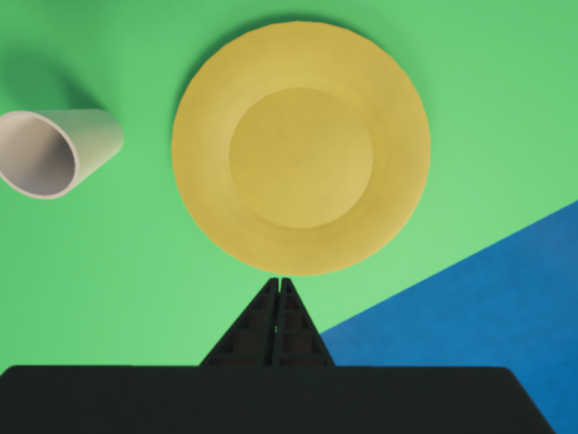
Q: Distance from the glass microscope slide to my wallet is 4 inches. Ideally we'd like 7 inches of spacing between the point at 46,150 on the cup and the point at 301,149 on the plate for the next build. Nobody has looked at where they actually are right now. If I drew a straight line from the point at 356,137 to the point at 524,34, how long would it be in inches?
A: About 7 inches
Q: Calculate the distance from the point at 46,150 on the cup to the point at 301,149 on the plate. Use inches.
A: About 9 inches
